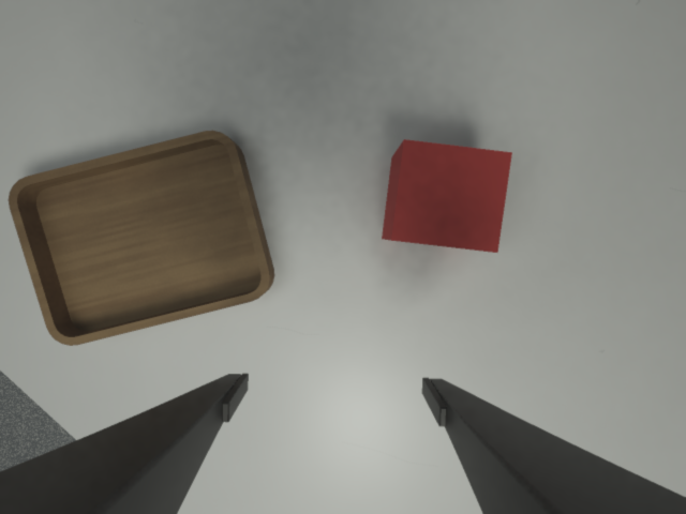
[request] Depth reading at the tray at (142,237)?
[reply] 191 millimetres
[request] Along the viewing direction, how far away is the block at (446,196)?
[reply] 157 millimetres
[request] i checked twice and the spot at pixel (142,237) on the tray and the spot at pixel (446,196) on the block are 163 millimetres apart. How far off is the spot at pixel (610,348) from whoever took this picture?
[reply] 217 millimetres
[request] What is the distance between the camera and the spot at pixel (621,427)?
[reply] 220 millimetres
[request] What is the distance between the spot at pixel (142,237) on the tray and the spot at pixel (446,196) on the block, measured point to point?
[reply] 163 millimetres
